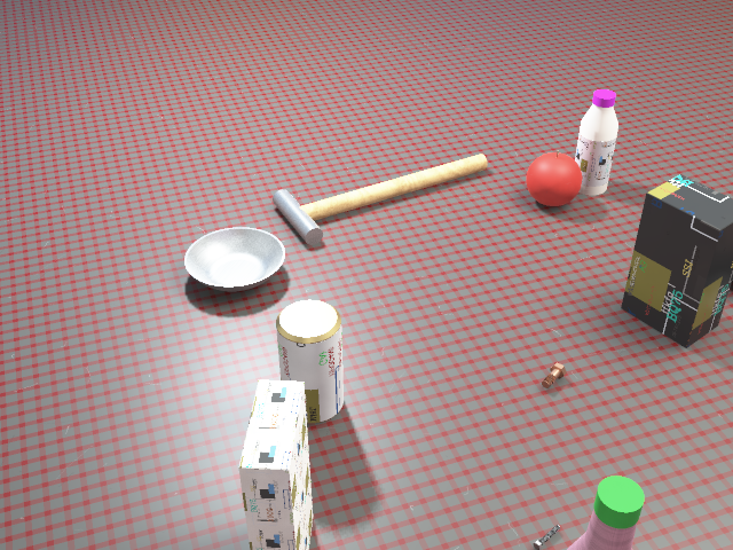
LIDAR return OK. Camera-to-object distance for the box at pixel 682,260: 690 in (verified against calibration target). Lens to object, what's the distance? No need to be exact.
About 39 in, going by the photo. Is 690 in a typo?
